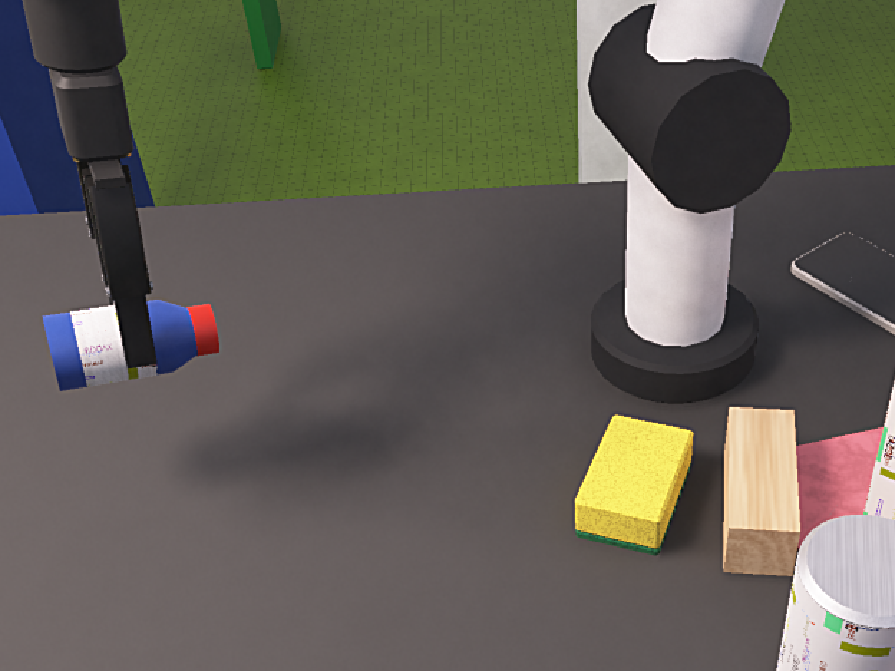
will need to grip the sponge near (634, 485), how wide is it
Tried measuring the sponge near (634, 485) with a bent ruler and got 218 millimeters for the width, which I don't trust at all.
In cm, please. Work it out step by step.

Depth ≈ 73.3 cm
Endpoints: (590, 468), (678, 500)
Size in the image = √((678 - 590)² + (500 - 468)²) = 94 px
Focal length ≈ 1170 px
Actual size = depth × size in the image / focal length = 73.3 × 94 / 1170 = 5.9 cm
